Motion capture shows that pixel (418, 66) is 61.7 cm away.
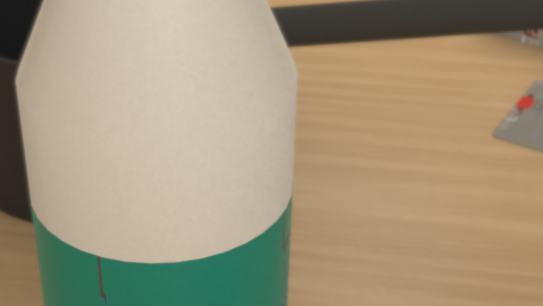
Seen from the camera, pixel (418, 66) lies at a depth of 61.7 cm.
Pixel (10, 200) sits 47.1 cm from the camera.
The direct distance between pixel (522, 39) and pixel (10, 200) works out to 34.8 cm.
